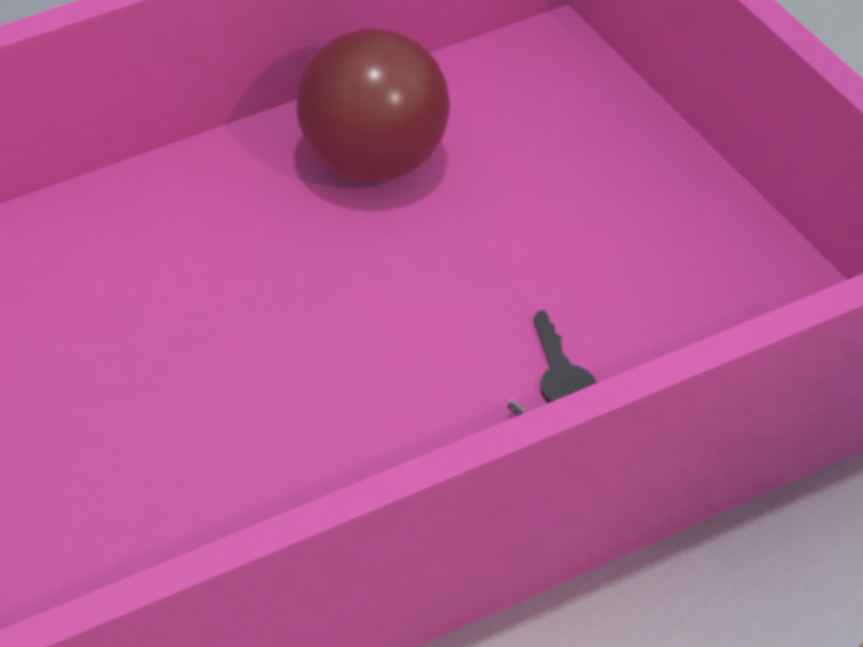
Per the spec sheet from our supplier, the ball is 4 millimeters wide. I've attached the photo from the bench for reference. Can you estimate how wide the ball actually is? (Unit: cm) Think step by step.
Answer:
4 millimeters can't be right, so I'll go by the picture.
Distance from the camera: about 94.3 cm
Edges: (304, 139), (439, 71)
Apparent size = sqrt((439 - 304)^2 + (139 - 71)^2) = 151 px
Focal length: about 2590 px
Real size = distance from the camera * apparent size / focal length = 94.3 * 151 / 2590 = 5.5 cm
